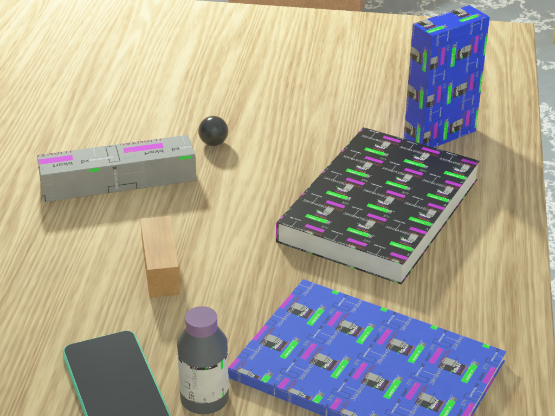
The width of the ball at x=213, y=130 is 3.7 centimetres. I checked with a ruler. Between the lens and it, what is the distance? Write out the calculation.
Actual size = 3.7 cm, as given
Edge pixels: (198, 131), (227, 131)
Apparent size = 227 - 198 = 29 px
Focal length ≈ 1220 px
Distance from the camera = focal length · actual size / apparent size = 1220 · 3.7 / 29 = 155.7 cm
